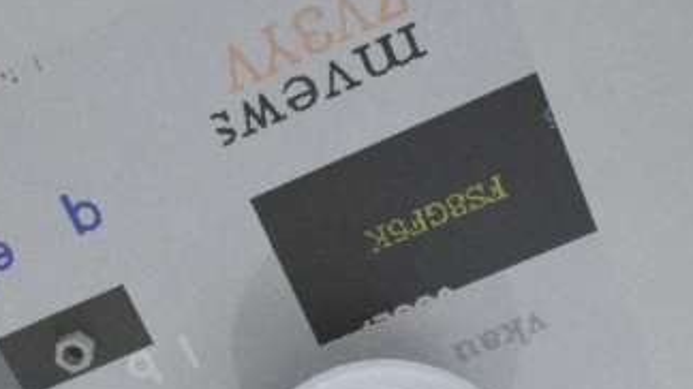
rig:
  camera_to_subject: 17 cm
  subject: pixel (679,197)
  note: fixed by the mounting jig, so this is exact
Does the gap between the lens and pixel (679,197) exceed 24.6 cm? no
